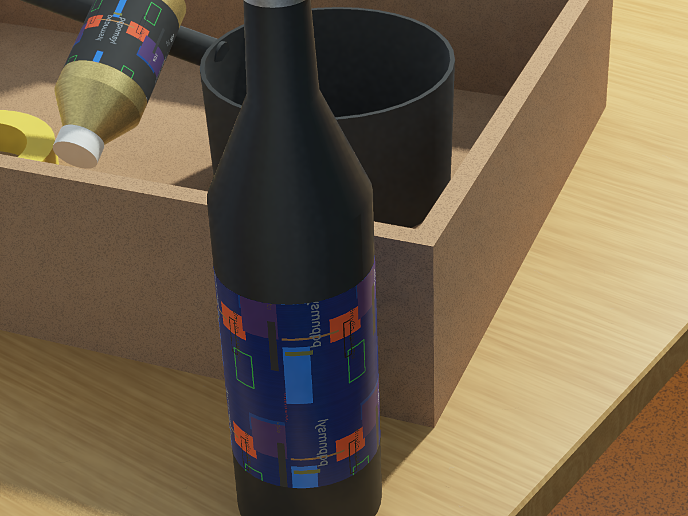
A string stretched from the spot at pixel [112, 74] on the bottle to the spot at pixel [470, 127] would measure 29 cm.
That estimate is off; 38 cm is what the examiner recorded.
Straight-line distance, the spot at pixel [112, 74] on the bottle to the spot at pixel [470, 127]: 38 cm.
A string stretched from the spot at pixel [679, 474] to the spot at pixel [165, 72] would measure 153 cm.
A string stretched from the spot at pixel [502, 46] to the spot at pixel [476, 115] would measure 7 cm.
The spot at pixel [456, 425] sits 109 cm from the camera.
